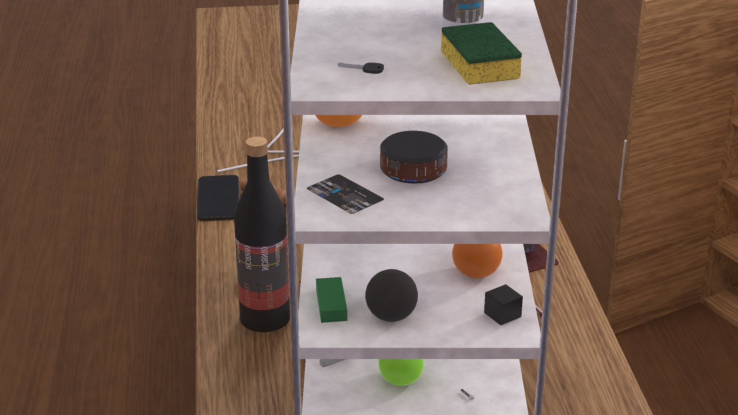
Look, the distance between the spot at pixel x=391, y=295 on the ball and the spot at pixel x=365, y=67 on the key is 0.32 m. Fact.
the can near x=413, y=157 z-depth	1.75 m
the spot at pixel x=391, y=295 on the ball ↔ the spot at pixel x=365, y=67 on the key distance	0.32 m
